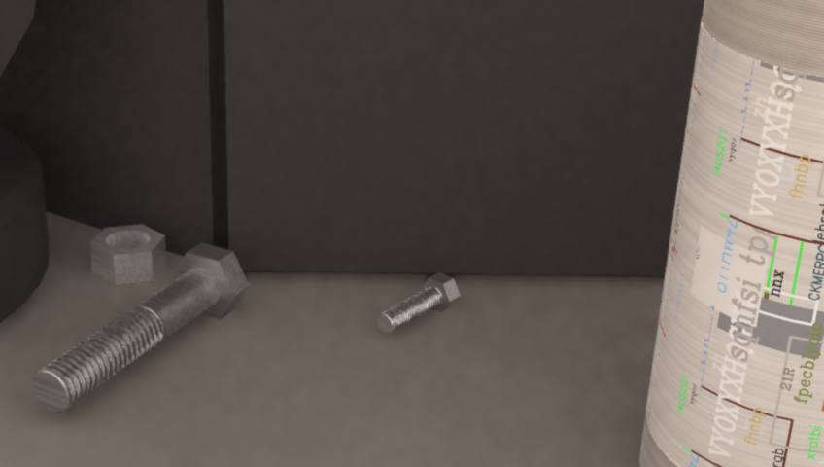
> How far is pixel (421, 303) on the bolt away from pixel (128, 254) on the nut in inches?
About 3.5 inches.
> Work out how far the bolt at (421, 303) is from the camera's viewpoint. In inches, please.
About 14.7 inches.
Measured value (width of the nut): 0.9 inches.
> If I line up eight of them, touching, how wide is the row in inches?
7.2 inches.
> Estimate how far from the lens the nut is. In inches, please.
About 16.1 inches.
